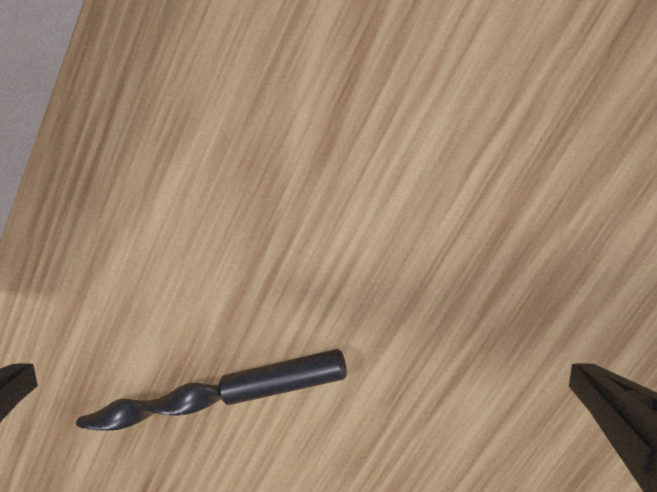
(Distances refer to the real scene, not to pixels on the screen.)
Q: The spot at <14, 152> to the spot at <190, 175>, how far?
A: 5.3 cm
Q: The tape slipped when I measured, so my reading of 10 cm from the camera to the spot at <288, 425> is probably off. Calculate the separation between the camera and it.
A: 17.1 cm
